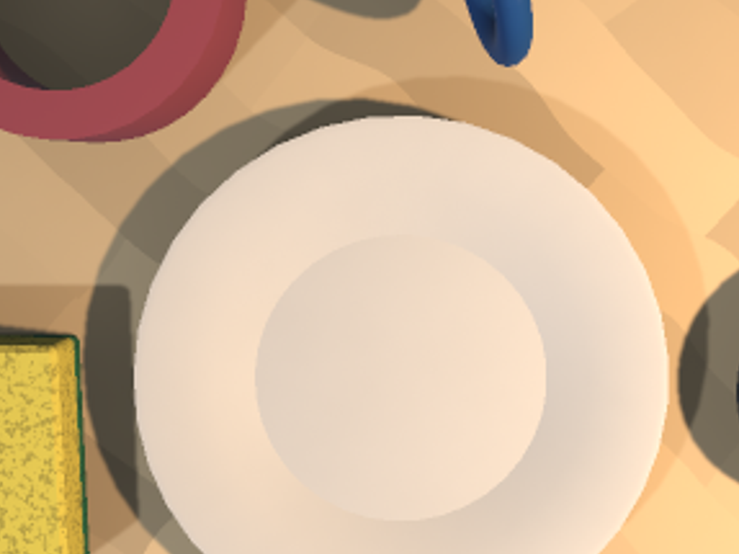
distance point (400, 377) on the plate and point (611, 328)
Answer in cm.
7.6 centimetres.
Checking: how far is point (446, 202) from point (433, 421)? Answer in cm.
7.9 centimetres.
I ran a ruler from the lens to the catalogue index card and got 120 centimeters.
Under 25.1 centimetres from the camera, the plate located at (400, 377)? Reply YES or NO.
NO.
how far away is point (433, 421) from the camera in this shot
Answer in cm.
38.5 centimetres.
